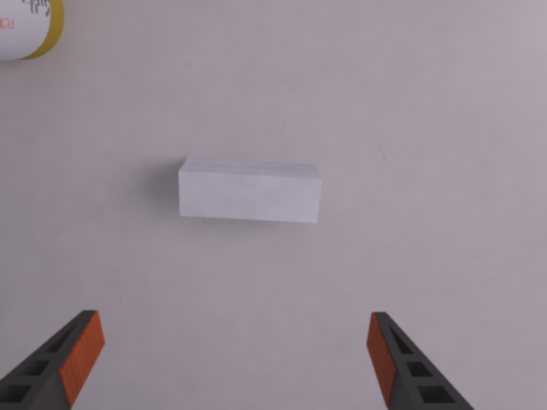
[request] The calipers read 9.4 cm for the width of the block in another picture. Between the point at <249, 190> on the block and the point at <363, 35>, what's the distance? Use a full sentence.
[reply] The distance from the point at <249, 190> on the block to the point at <363, 35> is 11 cm.
